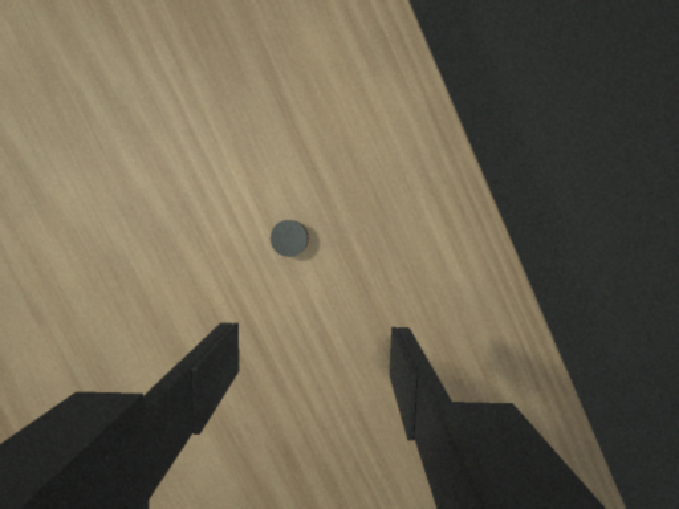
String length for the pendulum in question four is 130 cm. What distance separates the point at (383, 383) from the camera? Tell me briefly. Somewhere near 26.8 cm.
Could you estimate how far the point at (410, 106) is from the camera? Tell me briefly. It's roughly 25.2 cm from the lens.
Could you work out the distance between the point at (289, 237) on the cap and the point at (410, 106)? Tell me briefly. Estimated: 13.2 cm.
